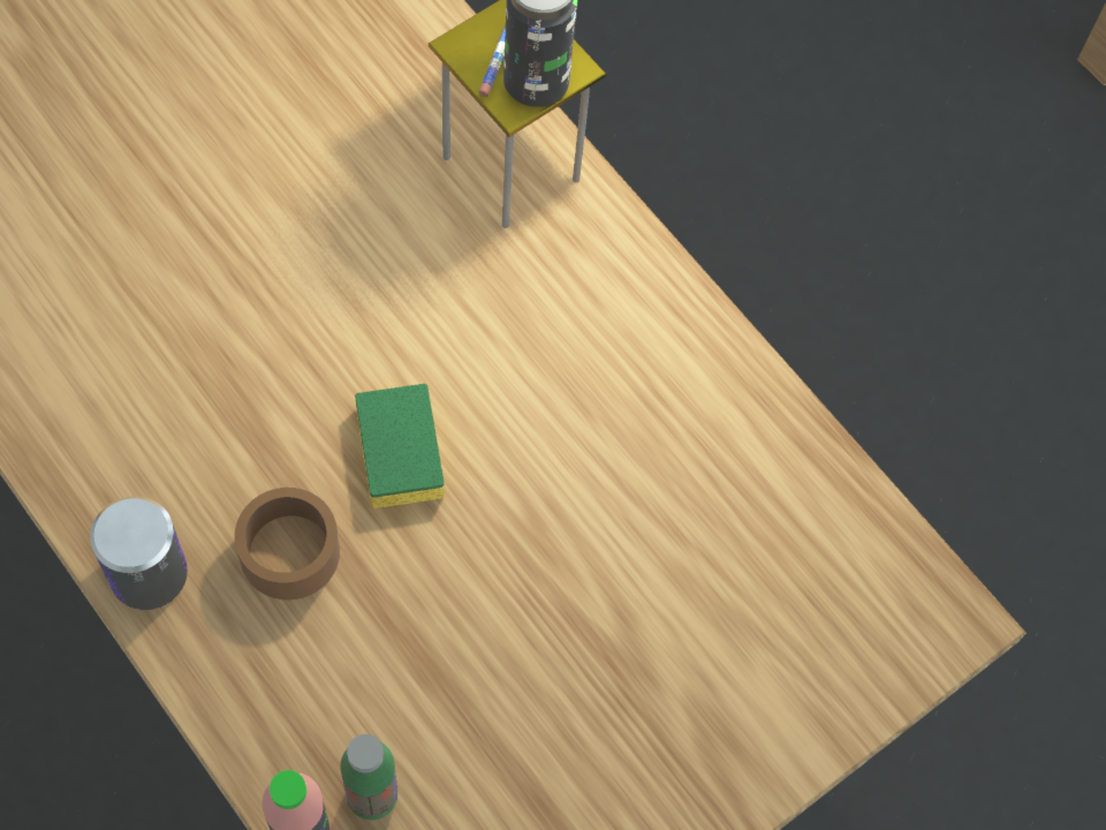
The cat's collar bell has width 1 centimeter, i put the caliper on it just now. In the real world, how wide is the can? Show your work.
Distance from the camera ≈ 171.6 cm
Edges: (102, 571), (176, 535)
Span in the image = sqrt((176 - 102)^2 + (571 - 535)^2) = 82 px
Focal length ≈ 1910 px
Physical span = distance from the camera * span in the image / focal length = 171.6 * 82 / 1910 = 7.4 cm
